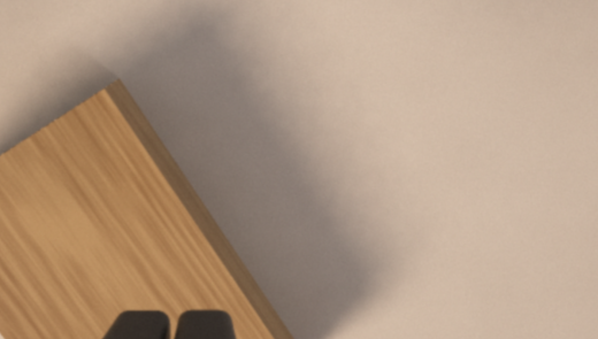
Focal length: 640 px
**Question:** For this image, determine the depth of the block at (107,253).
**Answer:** about 150 millimeters

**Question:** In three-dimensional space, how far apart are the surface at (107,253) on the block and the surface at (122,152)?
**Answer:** about 25 millimeters

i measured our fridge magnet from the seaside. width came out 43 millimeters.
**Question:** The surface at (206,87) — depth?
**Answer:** about 175 millimeters

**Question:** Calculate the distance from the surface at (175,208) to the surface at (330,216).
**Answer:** about 55 millimeters

